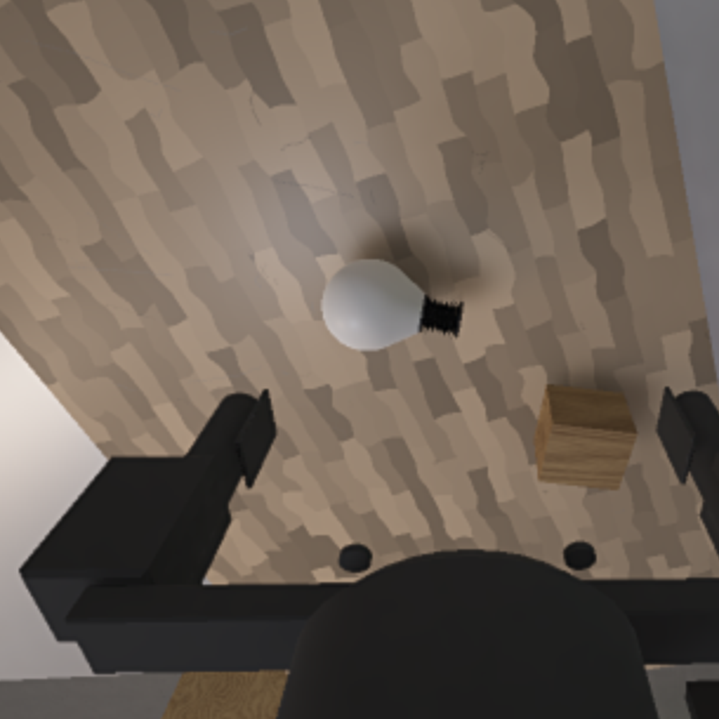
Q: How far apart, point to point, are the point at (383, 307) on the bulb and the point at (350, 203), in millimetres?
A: Roughly 50 millimeters
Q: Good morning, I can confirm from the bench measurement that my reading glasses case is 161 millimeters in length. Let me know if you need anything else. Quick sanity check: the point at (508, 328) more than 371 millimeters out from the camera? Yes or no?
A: No
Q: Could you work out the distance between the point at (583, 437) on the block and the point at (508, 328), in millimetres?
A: Roughly 60 millimeters
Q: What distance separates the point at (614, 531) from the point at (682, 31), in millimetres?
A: Roughly 270 millimeters
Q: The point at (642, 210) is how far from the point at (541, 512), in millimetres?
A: Roughly 188 millimeters
